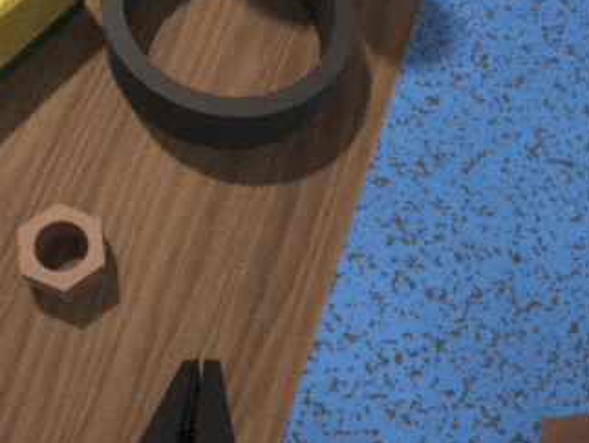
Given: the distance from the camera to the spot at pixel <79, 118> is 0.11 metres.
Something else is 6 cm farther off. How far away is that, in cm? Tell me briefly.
Going by the figure you gave, it's 17 cm.
